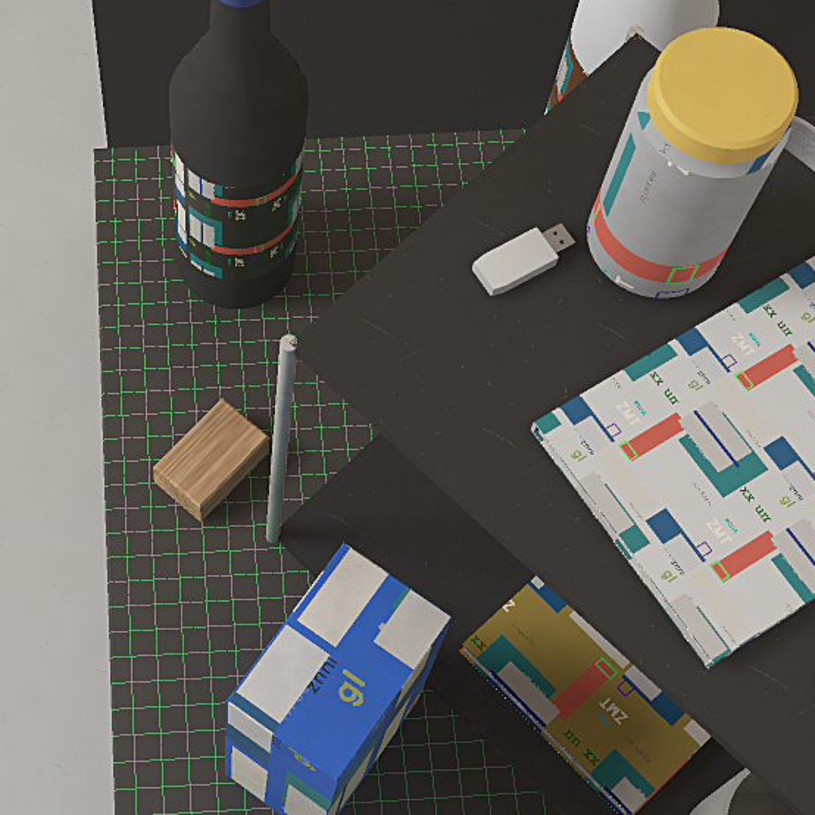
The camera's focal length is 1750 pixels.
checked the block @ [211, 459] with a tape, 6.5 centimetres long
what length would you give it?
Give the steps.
True size ≈ 6.5 cm (as stated)
No estimate is needed, so the answer is 6.5 cm.
